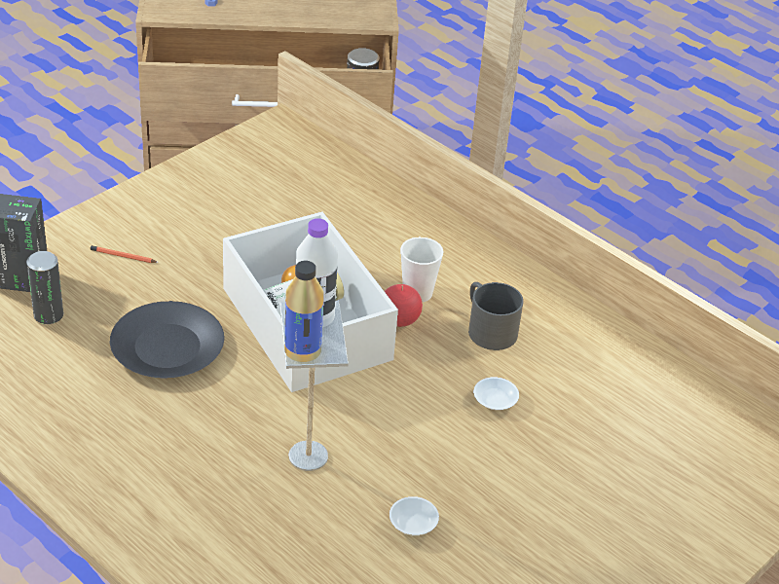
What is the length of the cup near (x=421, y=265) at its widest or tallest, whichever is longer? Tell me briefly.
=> It measures roughly 0.1 metres.
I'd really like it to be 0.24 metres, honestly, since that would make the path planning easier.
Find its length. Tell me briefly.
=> close to 0.1 metres
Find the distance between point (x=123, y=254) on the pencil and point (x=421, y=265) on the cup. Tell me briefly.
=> Looks like 0.57 metres.
